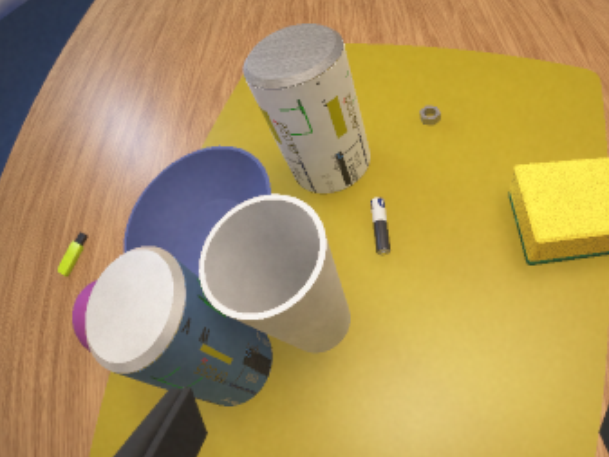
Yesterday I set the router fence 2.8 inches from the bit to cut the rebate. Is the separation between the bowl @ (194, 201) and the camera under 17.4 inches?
Yep.

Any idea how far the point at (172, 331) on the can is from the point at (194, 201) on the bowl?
8 inches.

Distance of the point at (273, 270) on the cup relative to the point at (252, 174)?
4.1 inches.

